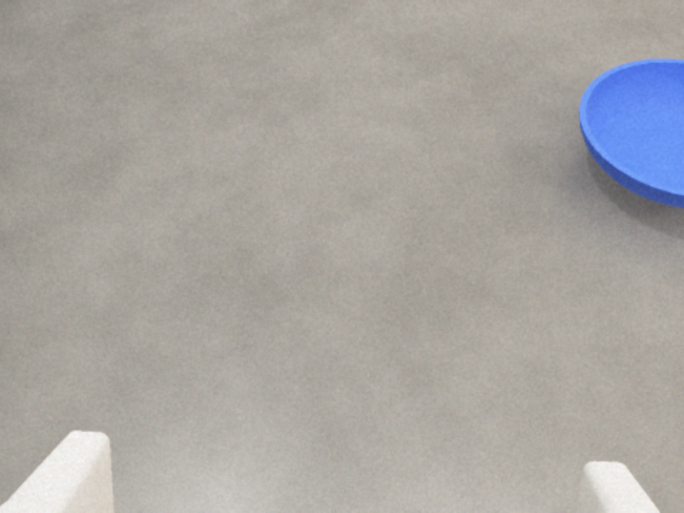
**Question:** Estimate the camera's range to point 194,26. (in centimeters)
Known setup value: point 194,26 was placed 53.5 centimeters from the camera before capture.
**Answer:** 53.5

